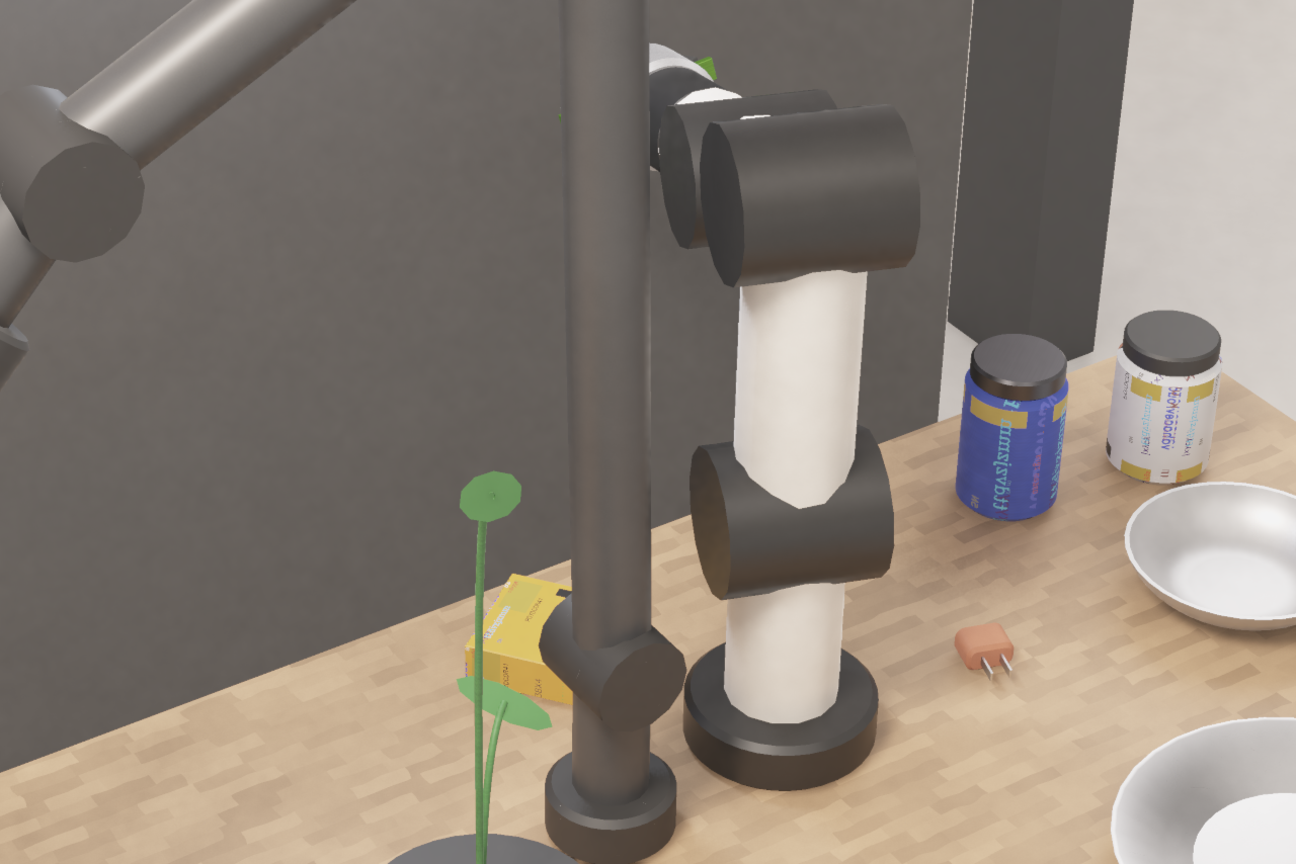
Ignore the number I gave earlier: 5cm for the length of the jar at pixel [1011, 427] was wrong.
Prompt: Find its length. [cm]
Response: 13cm.

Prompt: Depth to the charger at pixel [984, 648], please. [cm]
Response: 192cm.

